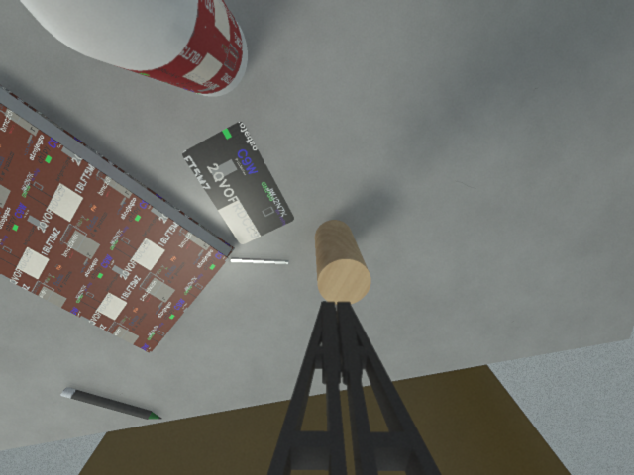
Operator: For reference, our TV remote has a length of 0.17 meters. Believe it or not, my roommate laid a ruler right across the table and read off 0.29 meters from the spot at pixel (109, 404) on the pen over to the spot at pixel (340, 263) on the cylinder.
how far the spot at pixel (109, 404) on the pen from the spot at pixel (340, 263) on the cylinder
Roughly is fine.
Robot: 0.29 meters
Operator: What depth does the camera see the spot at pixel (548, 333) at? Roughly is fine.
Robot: ~0.25 meters
